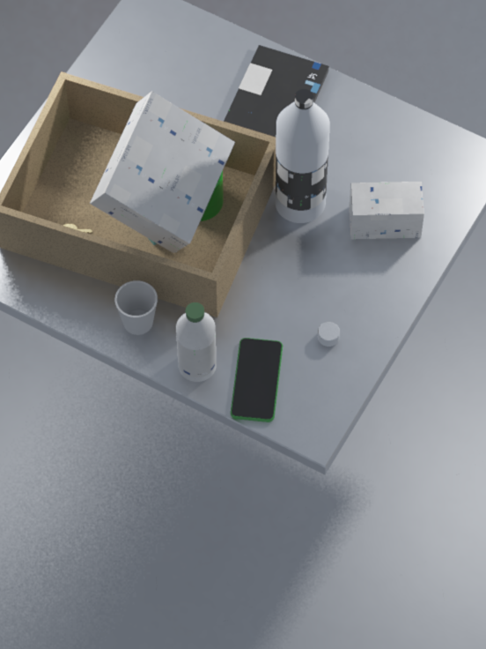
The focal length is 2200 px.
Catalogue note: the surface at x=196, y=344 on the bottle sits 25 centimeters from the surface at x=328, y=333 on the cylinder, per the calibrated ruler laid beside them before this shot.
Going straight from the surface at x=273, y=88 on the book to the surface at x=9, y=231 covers 55 centimeters.
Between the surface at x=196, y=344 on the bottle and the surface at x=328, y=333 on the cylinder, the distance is 25 centimeters.
